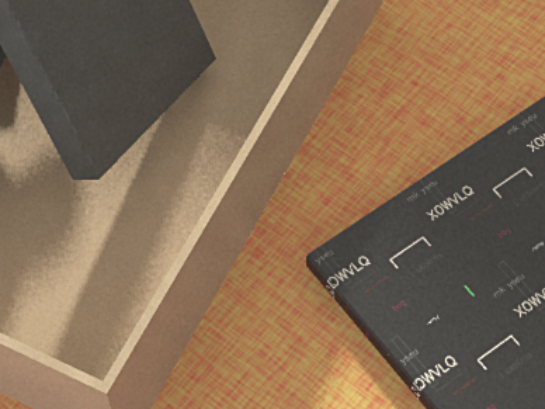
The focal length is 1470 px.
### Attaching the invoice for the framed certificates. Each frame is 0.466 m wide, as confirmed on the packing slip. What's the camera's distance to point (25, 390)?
0.699 m

